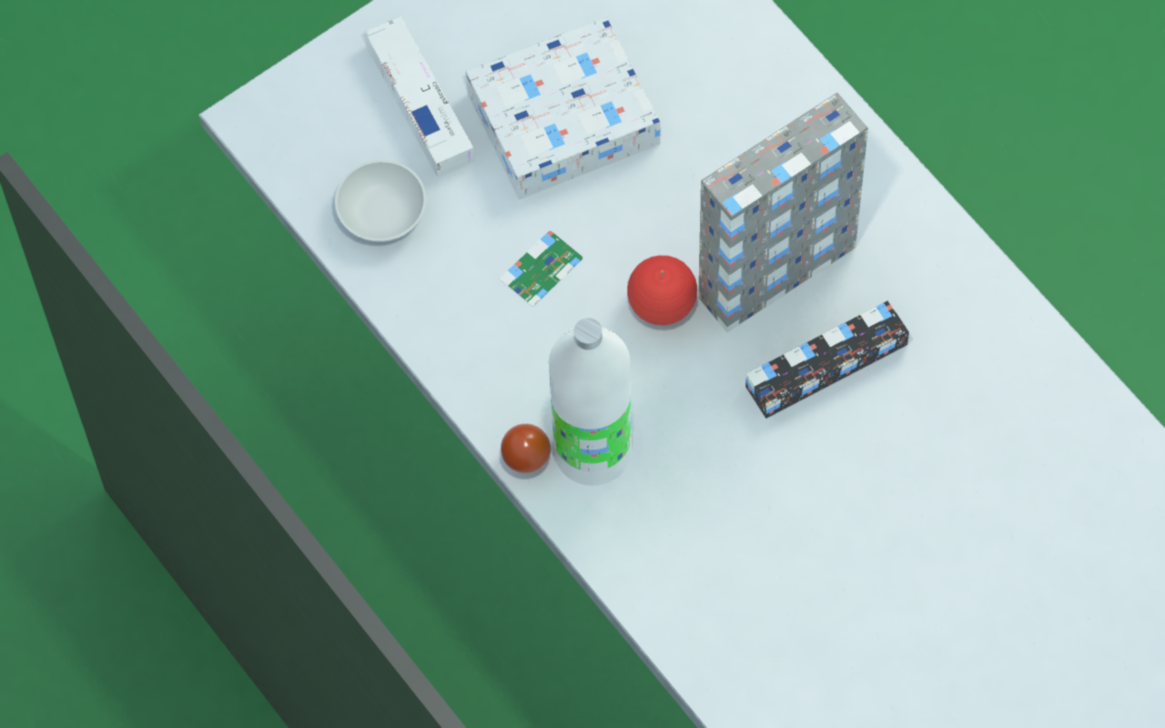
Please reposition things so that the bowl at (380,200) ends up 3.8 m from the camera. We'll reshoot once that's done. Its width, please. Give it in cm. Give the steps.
Distance from the camera ≈ 434.4 cm
Edges: (335, 201), (425, 201)
Apparent size = 425 − 335 = 90 px
Focal length ≈ 3730 px
Real size = distance from the camera × apparent size ÷ focal length = 434.4 × 90 ÷ 3730 = 10.5 cm
